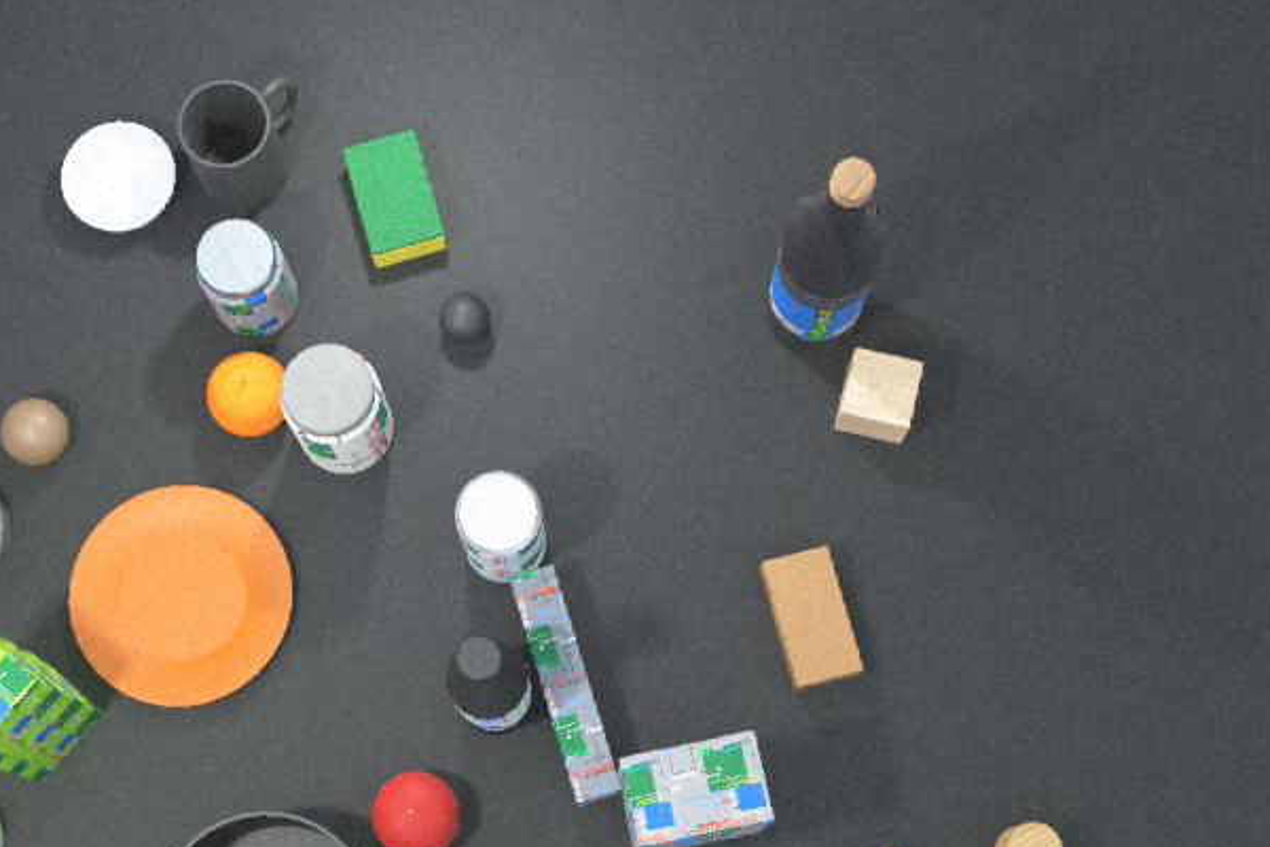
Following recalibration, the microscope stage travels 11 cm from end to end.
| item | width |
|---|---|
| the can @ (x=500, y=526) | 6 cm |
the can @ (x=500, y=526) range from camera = 151 cm
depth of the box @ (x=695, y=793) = 143 cm
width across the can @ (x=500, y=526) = 6 cm
